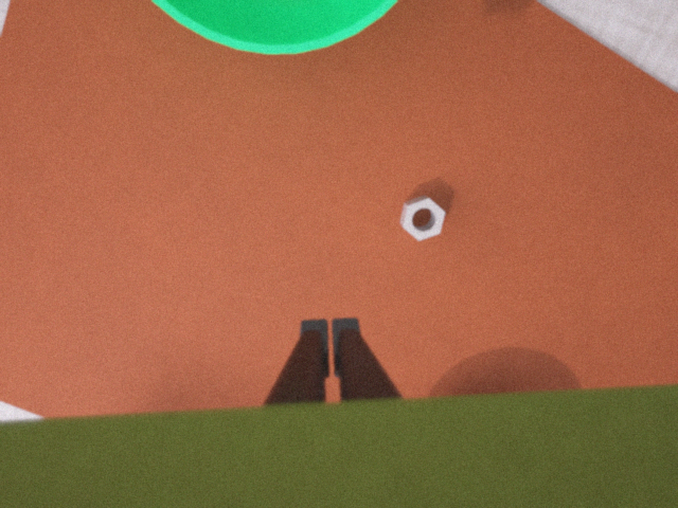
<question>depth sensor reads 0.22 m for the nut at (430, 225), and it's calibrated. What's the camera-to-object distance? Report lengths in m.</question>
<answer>0.22</answer>
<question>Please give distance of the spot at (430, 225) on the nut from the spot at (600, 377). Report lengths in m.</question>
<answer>0.15</answer>
